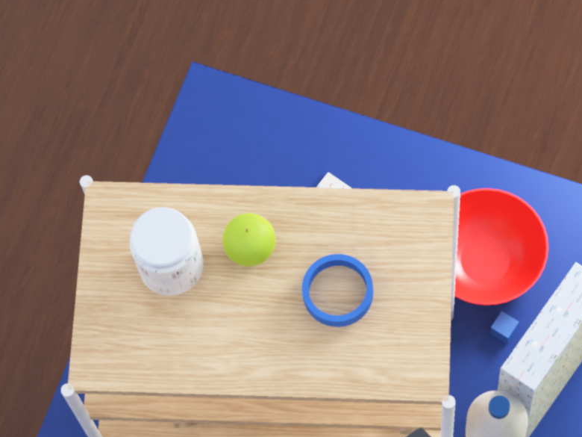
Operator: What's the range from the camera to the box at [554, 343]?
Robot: 9.6 feet
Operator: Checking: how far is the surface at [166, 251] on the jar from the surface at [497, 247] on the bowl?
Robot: 2.7 feet
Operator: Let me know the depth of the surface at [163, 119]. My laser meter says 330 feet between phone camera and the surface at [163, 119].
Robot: It looks closer to 14 feet, so I'd double-check that 330 feet.
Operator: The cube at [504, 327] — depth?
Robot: 10.6 feet
